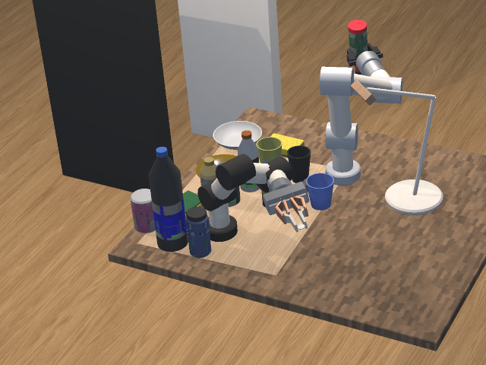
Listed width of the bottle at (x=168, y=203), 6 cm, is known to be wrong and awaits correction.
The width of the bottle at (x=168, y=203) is 8 cm.
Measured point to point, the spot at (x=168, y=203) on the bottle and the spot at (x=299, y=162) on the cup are 48 cm apart.
